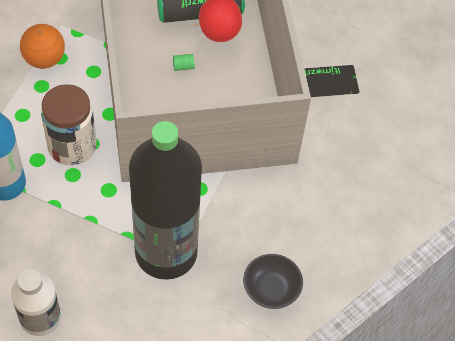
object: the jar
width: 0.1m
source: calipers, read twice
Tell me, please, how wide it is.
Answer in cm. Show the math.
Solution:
Actual size: about 10.0 cm (your figure)
So the width is 10.0 cm.
